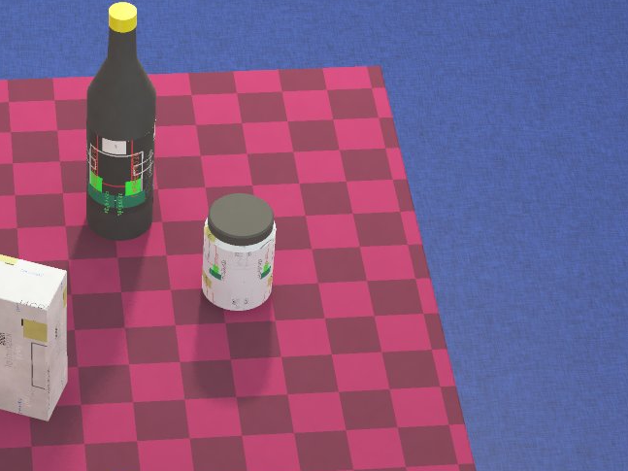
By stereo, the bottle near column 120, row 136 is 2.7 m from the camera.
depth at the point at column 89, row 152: 2.74 m
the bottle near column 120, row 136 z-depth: 2.7 m
